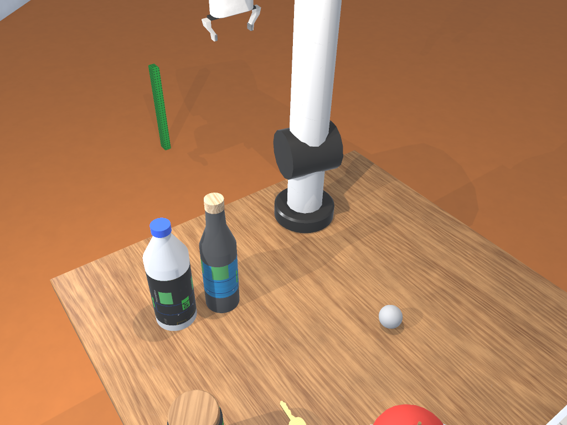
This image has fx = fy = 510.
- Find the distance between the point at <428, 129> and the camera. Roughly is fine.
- 262 centimetres
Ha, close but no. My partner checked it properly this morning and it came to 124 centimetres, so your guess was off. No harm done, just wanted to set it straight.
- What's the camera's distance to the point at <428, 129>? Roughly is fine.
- 124 centimetres
